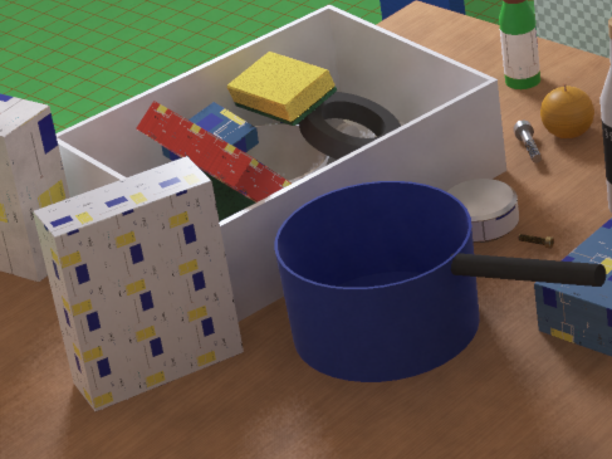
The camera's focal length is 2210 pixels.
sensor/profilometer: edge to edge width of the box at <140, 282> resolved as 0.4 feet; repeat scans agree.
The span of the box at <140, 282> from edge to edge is 0.4 feet.
